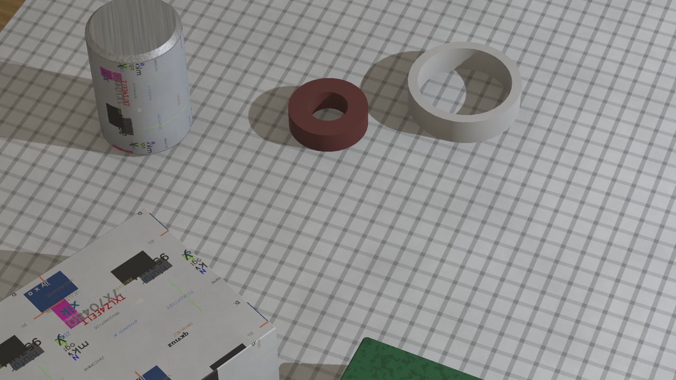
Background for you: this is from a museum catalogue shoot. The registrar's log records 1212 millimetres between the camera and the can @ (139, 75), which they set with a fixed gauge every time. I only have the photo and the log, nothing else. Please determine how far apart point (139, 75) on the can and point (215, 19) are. 178 millimetres.
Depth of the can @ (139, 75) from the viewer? 1212 millimetres.
